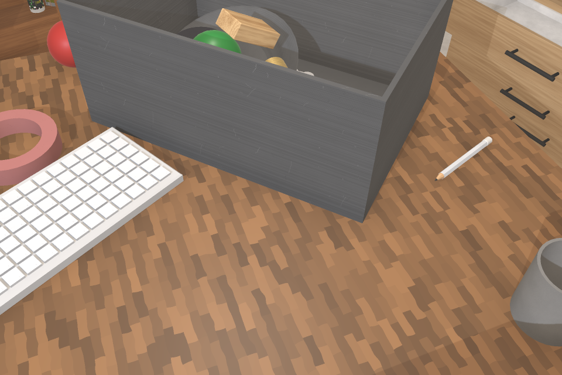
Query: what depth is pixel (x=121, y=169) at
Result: Close to 25.6 inches.
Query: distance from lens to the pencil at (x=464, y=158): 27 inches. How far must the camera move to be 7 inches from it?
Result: That comes to 20 inches.
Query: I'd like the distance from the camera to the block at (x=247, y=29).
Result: It's 25.8 inches away.
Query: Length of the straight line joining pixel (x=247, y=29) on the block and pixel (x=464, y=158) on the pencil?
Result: Straight line: 12.1 inches.
